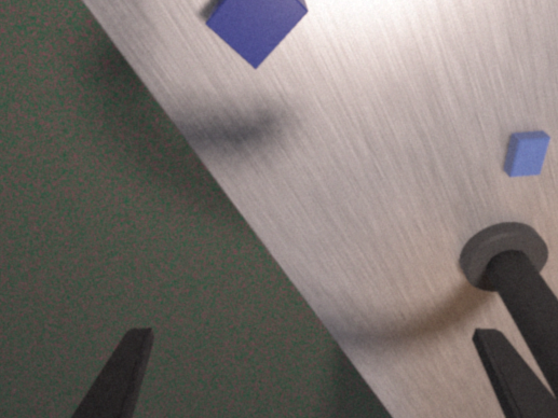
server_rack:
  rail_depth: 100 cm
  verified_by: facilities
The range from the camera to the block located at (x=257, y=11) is 31 cm.
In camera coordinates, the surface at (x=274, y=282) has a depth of 154 cm.
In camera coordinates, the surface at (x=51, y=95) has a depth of 115 cm.
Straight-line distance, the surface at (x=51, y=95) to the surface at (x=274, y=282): 88 cm.
